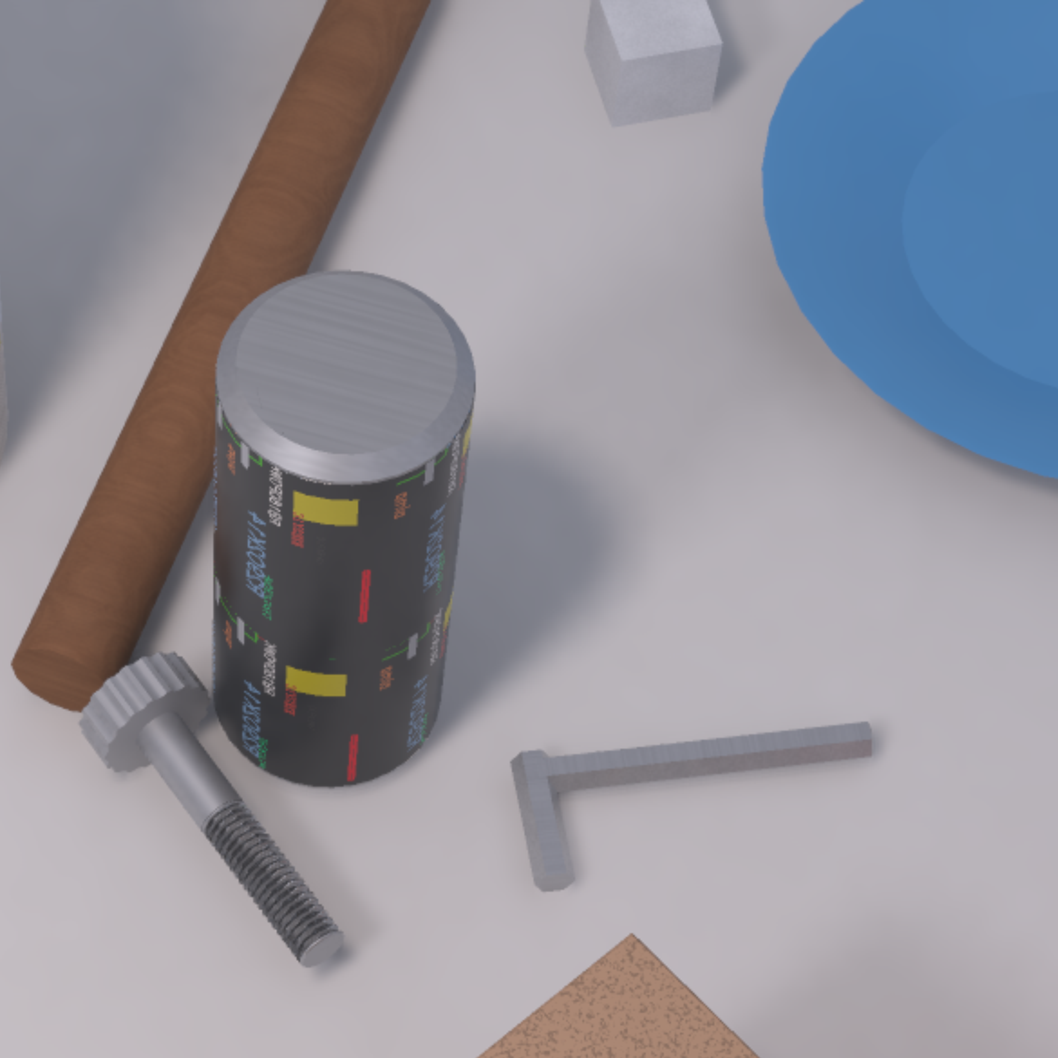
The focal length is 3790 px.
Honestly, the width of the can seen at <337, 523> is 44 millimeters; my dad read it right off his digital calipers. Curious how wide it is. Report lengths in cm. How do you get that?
Real size = 4.4 cm (your figure)
Answer: 4.4 cm
